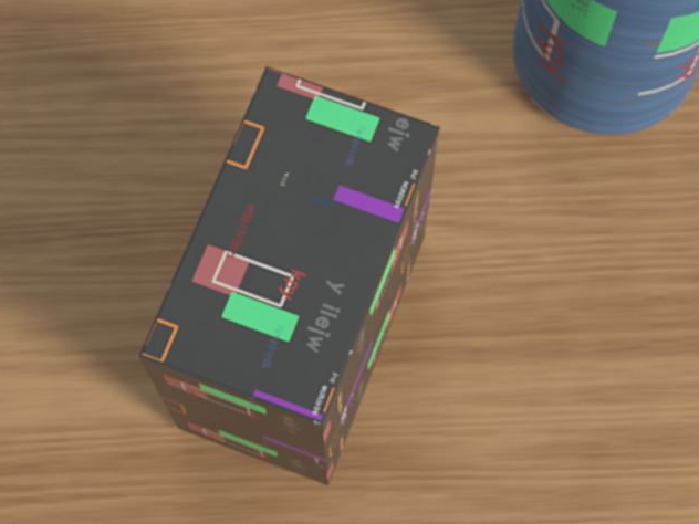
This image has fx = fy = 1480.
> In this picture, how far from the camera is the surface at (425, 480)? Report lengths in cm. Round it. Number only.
39
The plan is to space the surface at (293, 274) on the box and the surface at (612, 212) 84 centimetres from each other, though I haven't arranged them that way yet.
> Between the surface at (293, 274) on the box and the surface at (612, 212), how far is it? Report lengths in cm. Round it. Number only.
12
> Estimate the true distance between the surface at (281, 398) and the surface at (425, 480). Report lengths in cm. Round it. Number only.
9
